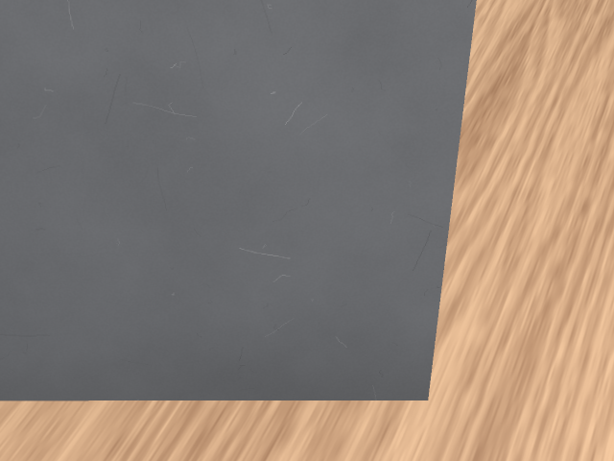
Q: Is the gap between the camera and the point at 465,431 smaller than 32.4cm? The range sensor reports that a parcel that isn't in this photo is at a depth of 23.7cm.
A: nope
